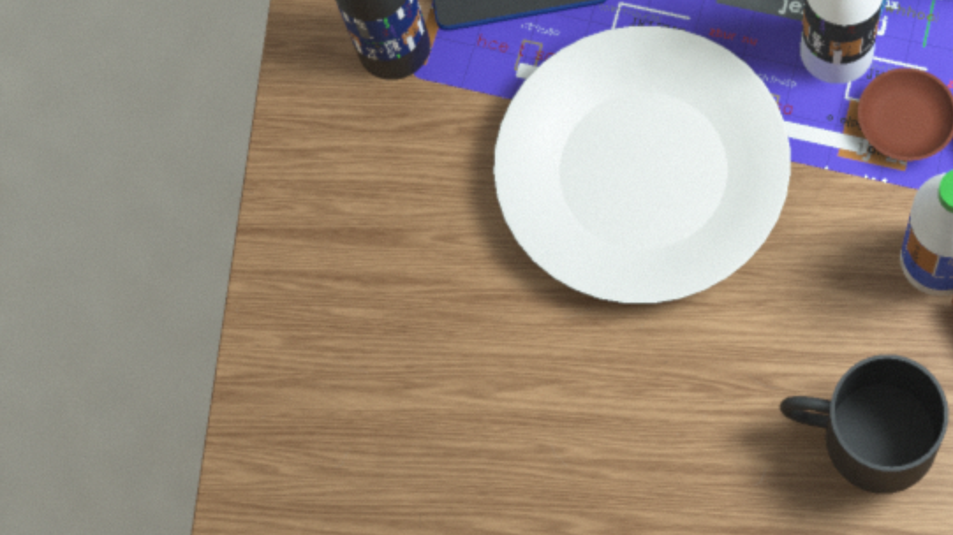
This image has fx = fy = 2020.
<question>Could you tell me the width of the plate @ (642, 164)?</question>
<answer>0.23 metres</answer>
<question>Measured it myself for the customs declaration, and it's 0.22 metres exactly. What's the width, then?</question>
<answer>0.22 metres</answer>
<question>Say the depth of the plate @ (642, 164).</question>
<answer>1.53 metres</answer>
